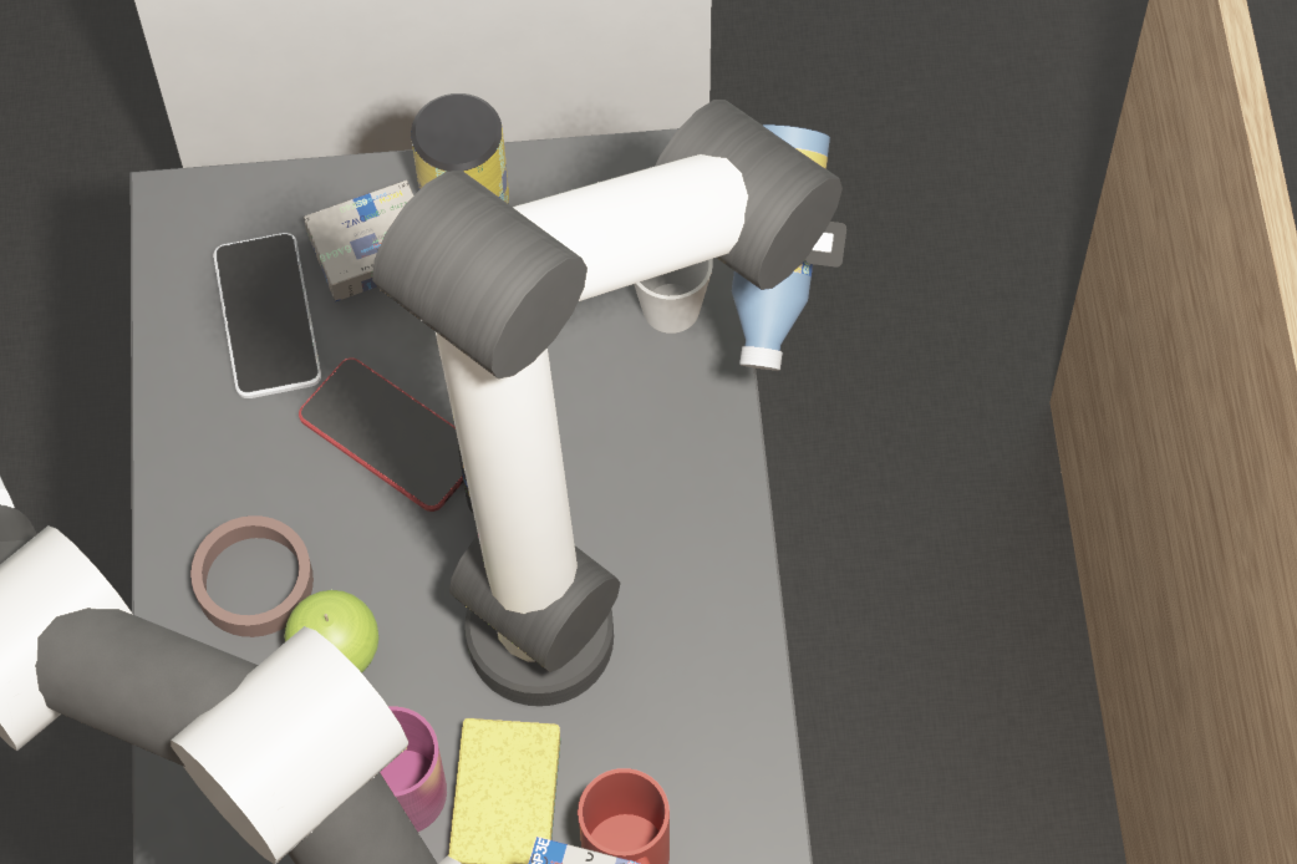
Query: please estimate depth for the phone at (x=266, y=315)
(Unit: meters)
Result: 2.41 m, roughly.
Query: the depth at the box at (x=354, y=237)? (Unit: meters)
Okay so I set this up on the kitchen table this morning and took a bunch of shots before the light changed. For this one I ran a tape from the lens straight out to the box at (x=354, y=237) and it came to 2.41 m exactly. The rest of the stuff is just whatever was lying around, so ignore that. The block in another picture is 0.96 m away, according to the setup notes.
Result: 2.41 m, as you mentioned.
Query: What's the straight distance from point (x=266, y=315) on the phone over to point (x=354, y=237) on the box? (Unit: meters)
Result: I get 0.1 m.
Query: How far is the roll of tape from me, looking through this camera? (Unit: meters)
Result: 2.31 m.
